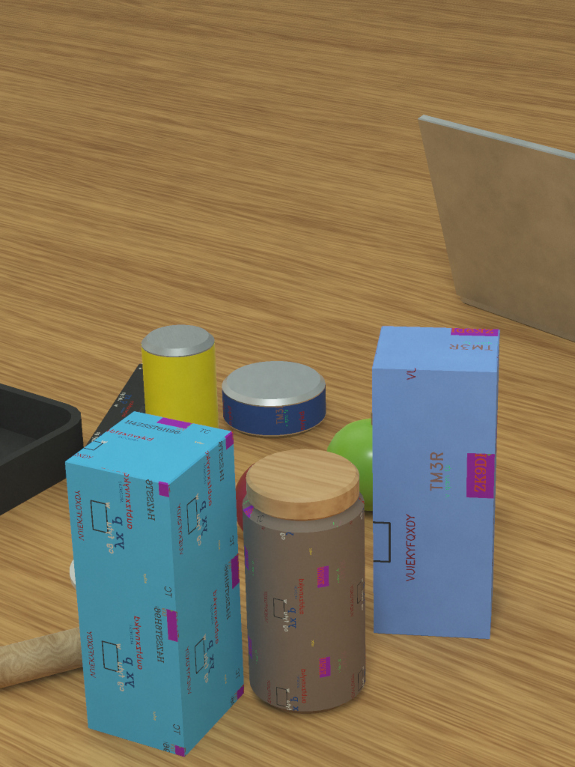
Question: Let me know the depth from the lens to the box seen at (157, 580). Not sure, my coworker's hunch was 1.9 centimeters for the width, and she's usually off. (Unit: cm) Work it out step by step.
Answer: Actual size ≈ 9.9 cm
Edge pixels: (75, 587), (238, 580)
Apparent size = √((238 - 75)² + (587 - 580)²) = 163 px
Focal length ≈ 1740 px
Distance from the camera = focal length · actual size / apparent size = 1740 · 9.9 / 163 = 105.7 cm
